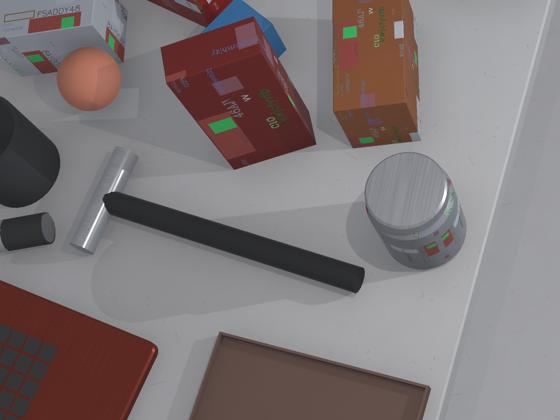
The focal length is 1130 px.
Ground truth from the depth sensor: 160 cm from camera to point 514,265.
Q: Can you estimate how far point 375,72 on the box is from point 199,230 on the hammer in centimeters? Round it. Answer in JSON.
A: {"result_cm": 19}
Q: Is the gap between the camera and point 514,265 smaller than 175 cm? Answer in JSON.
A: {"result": true}
